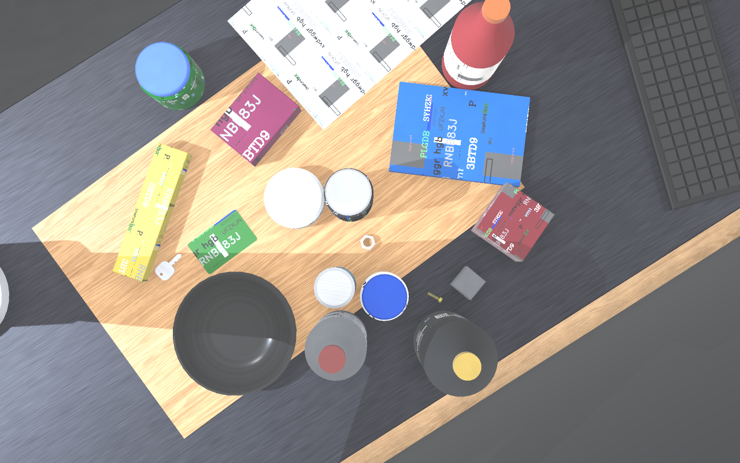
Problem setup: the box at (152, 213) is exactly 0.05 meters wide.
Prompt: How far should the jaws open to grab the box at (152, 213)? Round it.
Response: 0.05 meters

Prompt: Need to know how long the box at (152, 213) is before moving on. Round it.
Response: about 0.19 meters

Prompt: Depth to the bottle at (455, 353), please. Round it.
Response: about 1.04 meters

